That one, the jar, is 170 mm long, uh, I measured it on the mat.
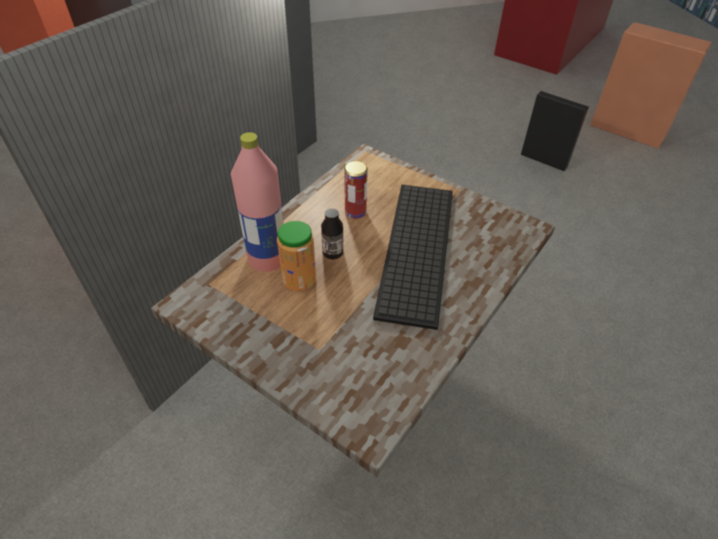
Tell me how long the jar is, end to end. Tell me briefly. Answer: 170 mm end to end.
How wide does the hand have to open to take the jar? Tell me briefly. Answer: 77 mm wide.
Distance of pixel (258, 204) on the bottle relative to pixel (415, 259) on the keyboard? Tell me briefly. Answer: 418 mm
